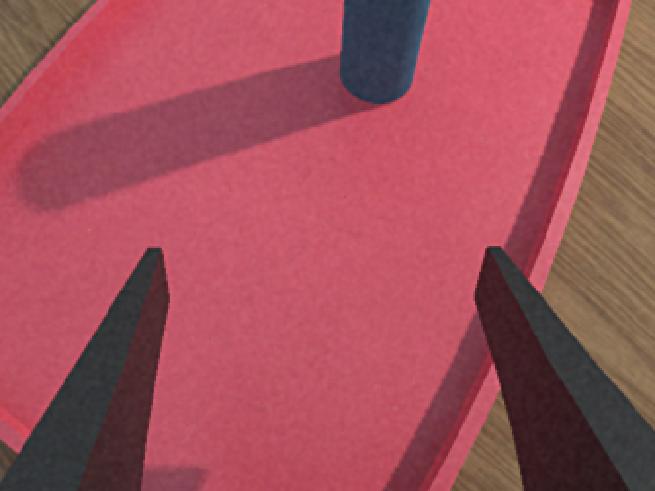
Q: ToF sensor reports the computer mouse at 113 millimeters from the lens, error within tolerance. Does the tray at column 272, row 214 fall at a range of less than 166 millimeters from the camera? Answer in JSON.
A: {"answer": false}
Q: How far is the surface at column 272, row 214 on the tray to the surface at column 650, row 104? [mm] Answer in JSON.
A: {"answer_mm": 171}
